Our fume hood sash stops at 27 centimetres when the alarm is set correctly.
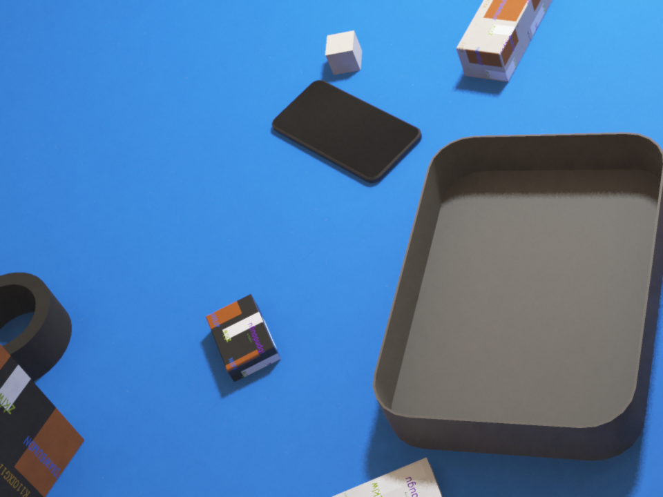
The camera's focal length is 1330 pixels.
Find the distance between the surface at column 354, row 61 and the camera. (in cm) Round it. 142 centimetres
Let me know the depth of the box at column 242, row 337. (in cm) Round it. 122 centimetres
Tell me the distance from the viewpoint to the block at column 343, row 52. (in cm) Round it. 141 centimetres
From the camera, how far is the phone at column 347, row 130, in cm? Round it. 137 centimetres
